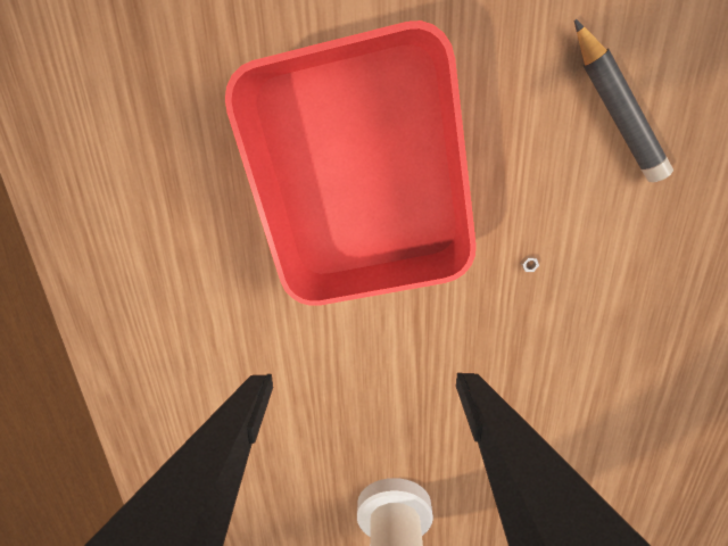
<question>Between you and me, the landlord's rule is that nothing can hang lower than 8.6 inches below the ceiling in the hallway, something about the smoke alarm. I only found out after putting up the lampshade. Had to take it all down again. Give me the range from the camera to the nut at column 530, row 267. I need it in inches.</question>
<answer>14 inches</answer>
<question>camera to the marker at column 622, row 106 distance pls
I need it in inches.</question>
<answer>11.5 inches</answer>
